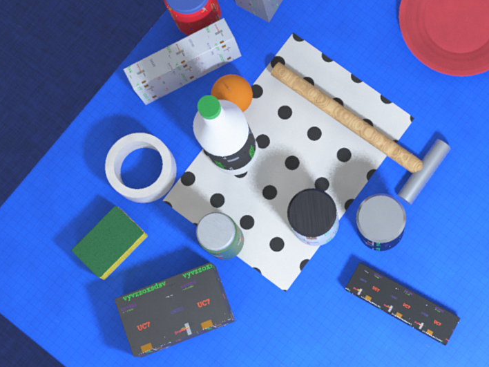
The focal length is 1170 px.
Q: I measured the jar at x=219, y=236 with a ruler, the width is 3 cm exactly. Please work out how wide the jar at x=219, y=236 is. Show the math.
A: Physical size ~ 3.0 cm (from the question)
No estimate is needed, so the answer is 3.0 cm.
